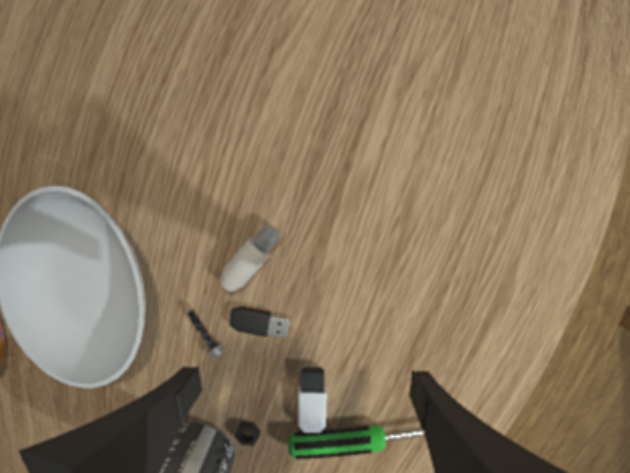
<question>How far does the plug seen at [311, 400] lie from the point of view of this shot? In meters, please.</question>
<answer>0.208 m</answer>
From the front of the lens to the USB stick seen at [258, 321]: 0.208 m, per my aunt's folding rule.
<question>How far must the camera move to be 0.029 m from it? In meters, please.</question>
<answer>0.179 m</answer>
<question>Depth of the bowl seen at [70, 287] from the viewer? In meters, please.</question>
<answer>0.213 m</answer>
